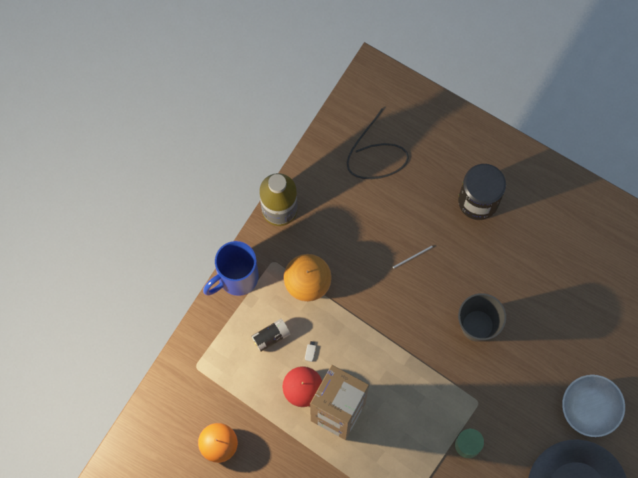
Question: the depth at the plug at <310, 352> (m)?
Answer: About 2.6 m.

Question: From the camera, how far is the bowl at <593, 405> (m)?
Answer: About 2.58 m.

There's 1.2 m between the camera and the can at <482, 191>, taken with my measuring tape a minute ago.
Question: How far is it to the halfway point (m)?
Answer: 0.6 m.

